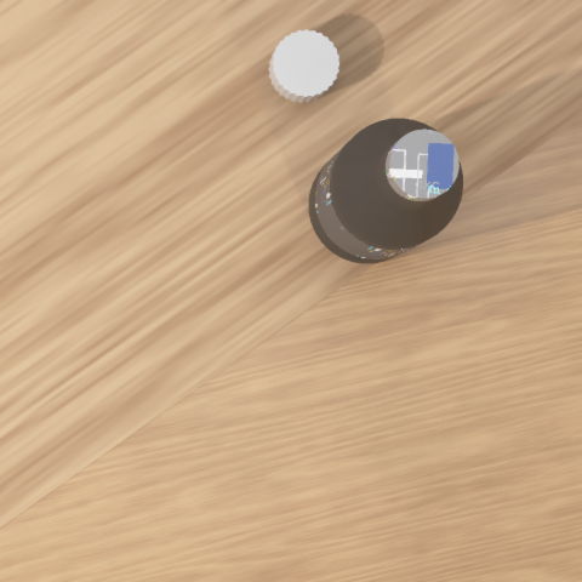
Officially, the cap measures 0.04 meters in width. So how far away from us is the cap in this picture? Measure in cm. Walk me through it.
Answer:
Physical span ≈ 4.0 cm (your figure)
Edge pixels: (275, 48), (331, 83)
Span in the image = sqrt((331 - 275)^2 + (83 - 48)^2) = 66 px
Focal length ≈ 2890 px
Depth = focal length * physical span / span in the image = 2890 * 4.0 / 66 = 175.2 cm
